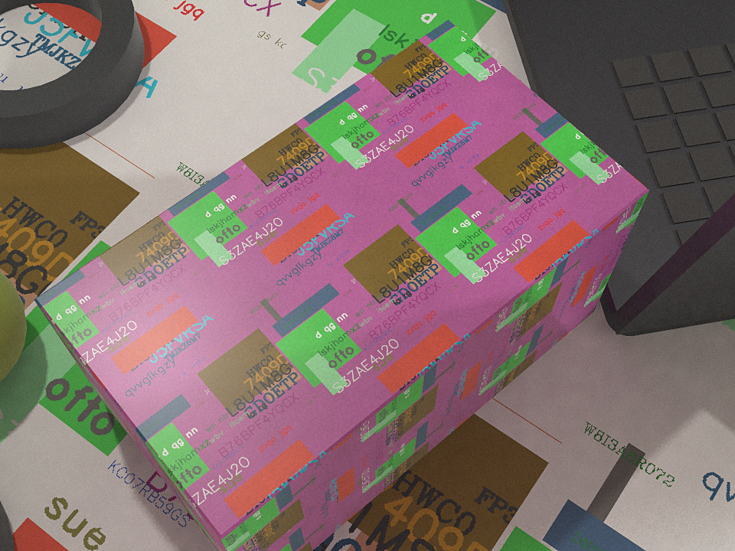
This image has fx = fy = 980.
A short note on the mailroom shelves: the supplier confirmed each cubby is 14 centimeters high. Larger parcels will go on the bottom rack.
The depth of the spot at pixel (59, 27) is 49.8 centimeters.
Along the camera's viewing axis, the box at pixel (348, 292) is 31.8 centimeters out.
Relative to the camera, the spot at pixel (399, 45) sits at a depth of 49.2 centimeters.
